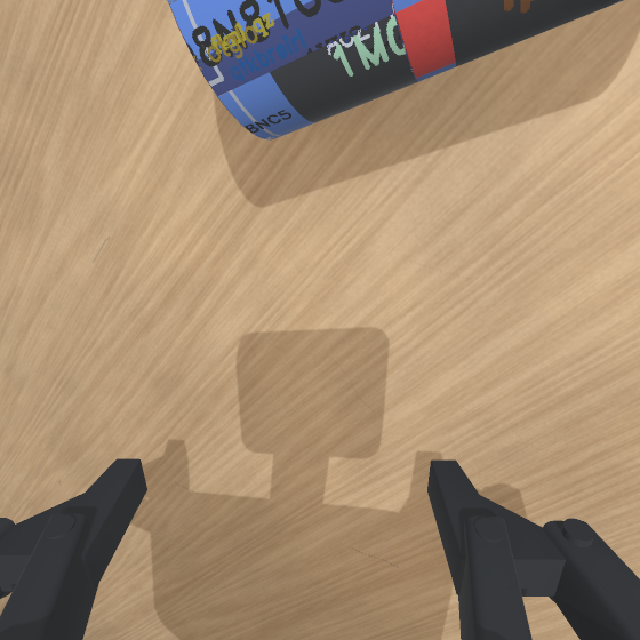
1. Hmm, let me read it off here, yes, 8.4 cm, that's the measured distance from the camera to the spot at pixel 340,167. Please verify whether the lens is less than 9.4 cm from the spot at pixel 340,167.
Yes
